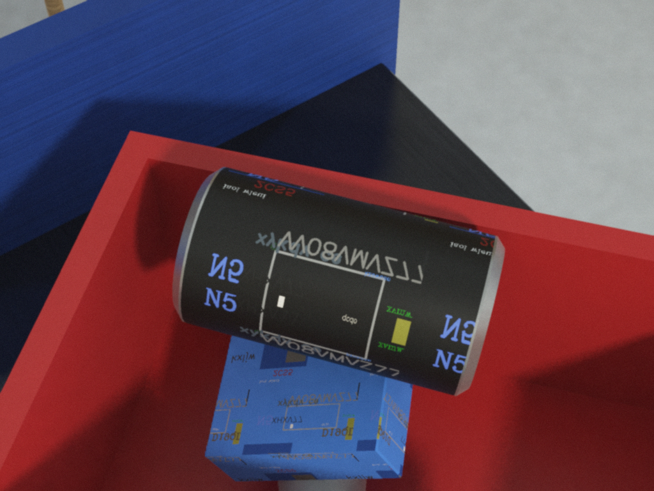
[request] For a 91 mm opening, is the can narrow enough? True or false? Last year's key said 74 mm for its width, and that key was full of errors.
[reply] true
